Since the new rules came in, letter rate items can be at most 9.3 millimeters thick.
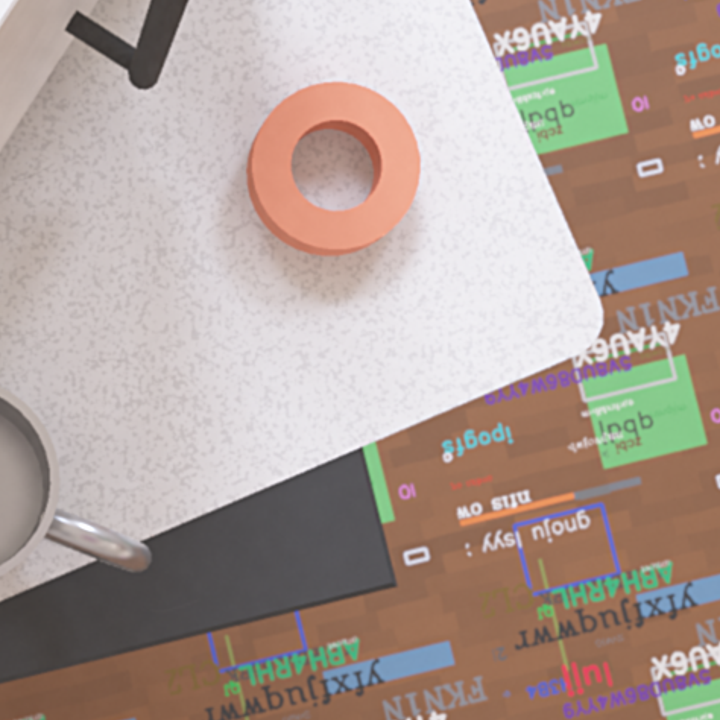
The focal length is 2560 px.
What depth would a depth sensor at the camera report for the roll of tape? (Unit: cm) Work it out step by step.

Physical size ≈ 6.2 cm
Opposite edges: (270, 231), (395, 106)
Apparent size = √((395 - 270)² + (231 - 106)²) = 177 px
Distance from the camera = focal length × physical size / apparent size = 2560 × 6.2 / 177 = 89.7 cm
